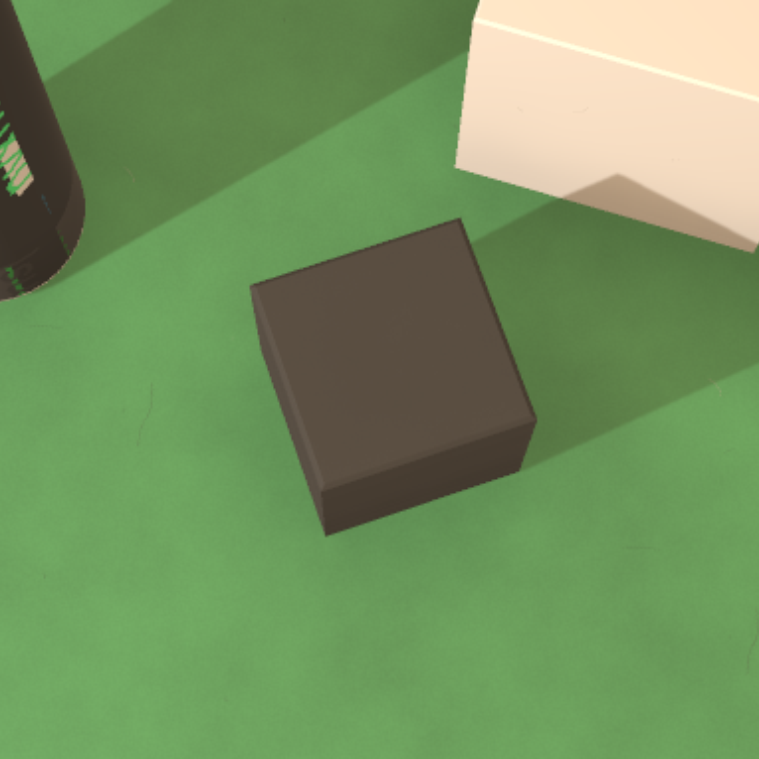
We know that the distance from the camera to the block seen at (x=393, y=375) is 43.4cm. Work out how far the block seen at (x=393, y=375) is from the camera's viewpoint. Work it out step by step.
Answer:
Distance from the camera = 43.4 cm (your figure)
No estimate is needed, so the answer is 43.4 cm.
